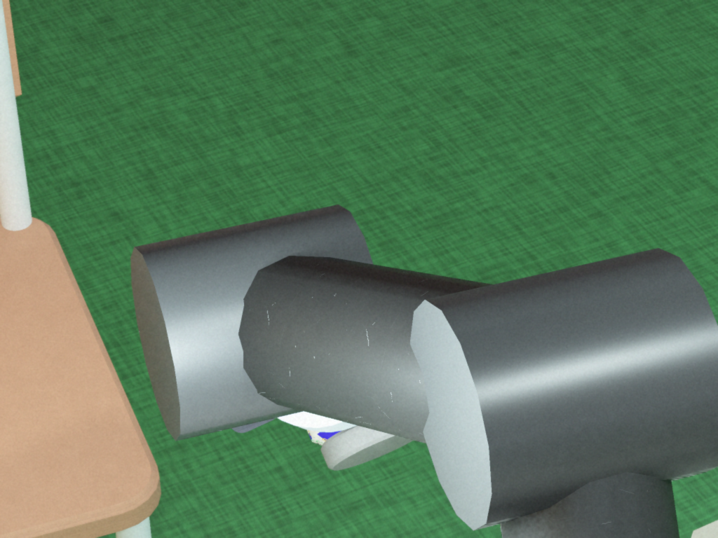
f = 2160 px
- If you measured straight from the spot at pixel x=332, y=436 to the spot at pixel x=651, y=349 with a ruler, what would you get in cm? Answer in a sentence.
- From the spot at pixel x=332, y=436 to the spot at pixel x=651, y=349 it is 41.7cm.
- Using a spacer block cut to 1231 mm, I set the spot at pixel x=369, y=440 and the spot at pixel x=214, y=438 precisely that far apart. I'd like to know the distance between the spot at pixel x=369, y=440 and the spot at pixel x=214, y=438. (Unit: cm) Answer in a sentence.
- The distance from the spot at pixel x=369, y=440 to the spot at pixel x=214, y=438 is 123.1cm.
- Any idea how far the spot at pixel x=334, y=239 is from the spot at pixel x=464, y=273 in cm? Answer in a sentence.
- From the spot at pixel x=334, y=239 to the spot at pixel x=464, y=273 it is 165.2cm.
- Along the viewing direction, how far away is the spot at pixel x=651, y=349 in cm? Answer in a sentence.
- The camera sees the spot at pixel x=651, y=349 at a depth of 82.5cm.
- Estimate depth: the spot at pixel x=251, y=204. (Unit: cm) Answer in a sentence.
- The depth at the spot at pixel x=251, y=204 is 276.7cm.
